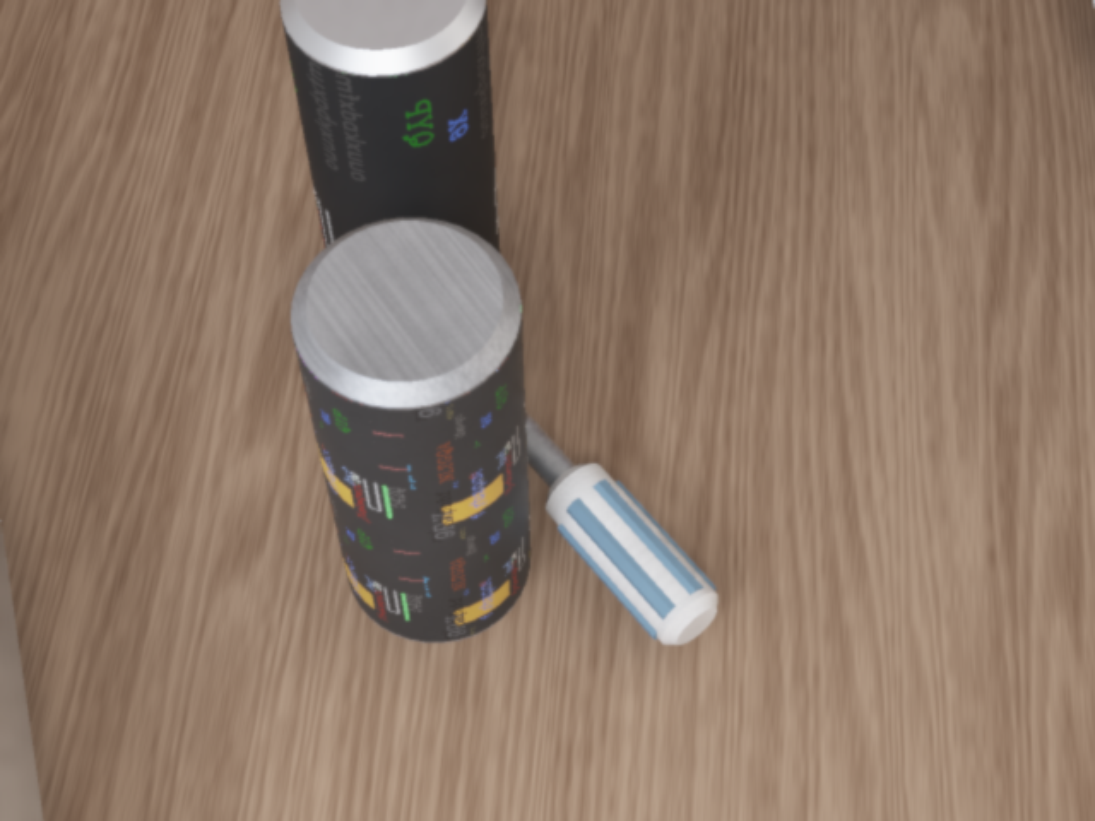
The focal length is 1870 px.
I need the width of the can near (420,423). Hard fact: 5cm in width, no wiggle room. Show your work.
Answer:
Actual span: about 5.0 cm (from the question)
There's nothing to calculate: the width is 5.0 cm.
